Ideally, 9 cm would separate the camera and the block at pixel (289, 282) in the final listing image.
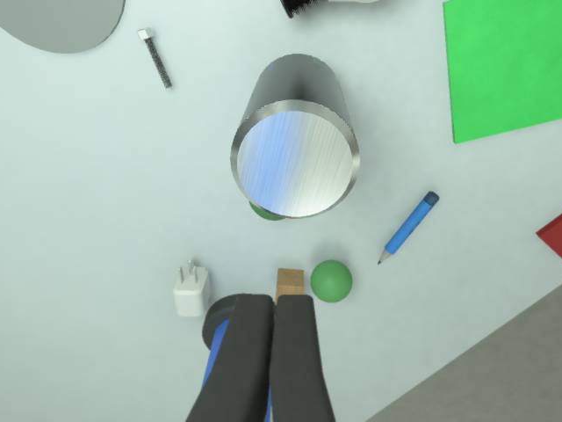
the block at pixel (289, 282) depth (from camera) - 37 cm.
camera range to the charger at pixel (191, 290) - 36 cm.
